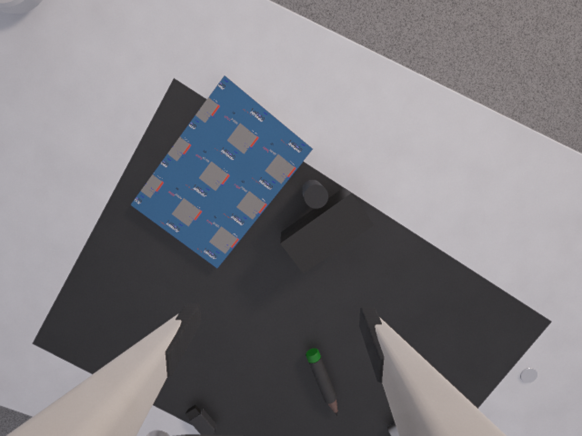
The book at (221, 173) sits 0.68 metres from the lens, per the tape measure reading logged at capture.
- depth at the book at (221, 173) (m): 0.68
